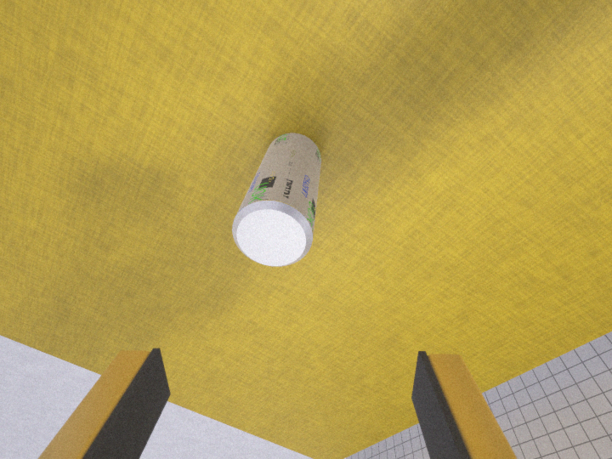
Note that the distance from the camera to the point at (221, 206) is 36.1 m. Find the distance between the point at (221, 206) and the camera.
I think there's been a mix-up: it looks like 36.1 centimetres, not 36.1 m.
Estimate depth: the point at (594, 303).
~39.6 centimetres.
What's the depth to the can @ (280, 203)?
~20 centimetres.
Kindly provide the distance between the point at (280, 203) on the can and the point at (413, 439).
~65.3 centimetres.
